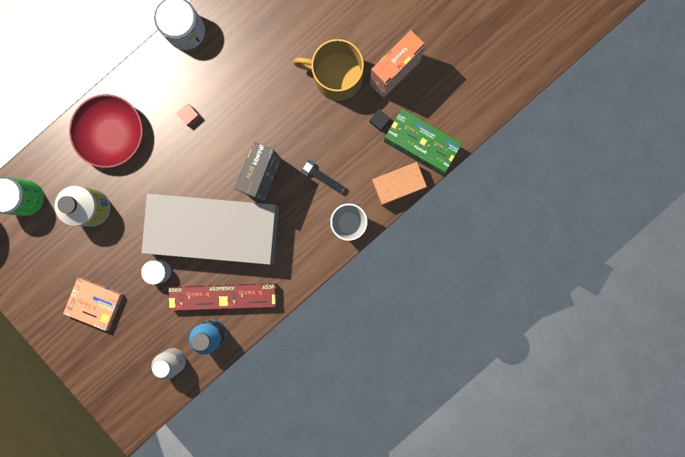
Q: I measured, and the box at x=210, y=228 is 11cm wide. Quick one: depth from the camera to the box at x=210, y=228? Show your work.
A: Actual size: about 11.0 cm (your figure)
Edges: (207, 259), (212, 199)
Apparent size = sqrt((212 - 207)^2 + (259 - 199)^2) = 60 px
Focal length: about 960 px
Depth = focal length * actual size / apparent size = 960 * 11.0 / 60 = 176.0 cm
